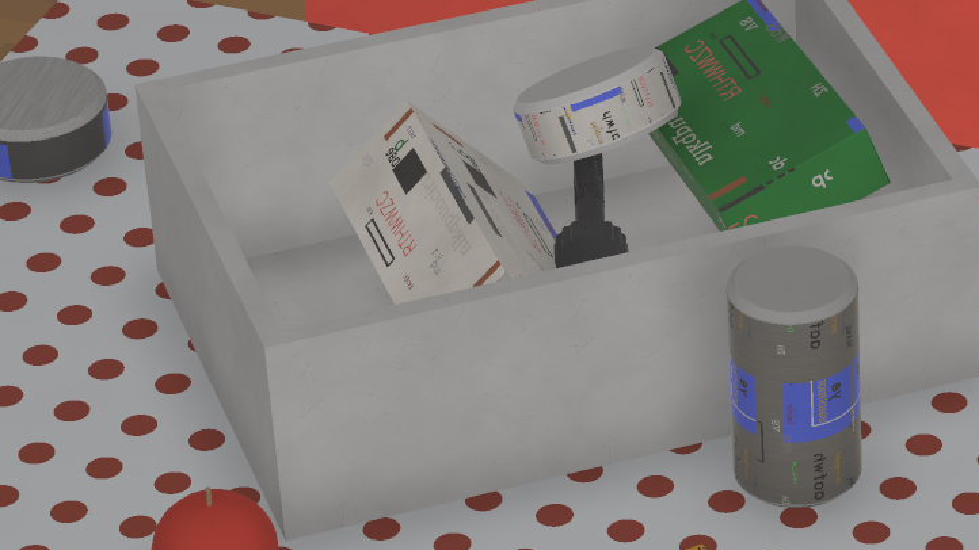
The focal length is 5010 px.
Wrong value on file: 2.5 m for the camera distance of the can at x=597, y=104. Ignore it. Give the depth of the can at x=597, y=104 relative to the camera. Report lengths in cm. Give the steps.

Actual span: about 8.4 cm
Opposite edges: (522, 134), (671, 76)
Apparent span = sqrt((671 - 522)^2 + (134 - 76)^2) = 160 px
Depth = focal length * actual span / apparent span = 5010 * 8.4 / 160 = 263.0 cm
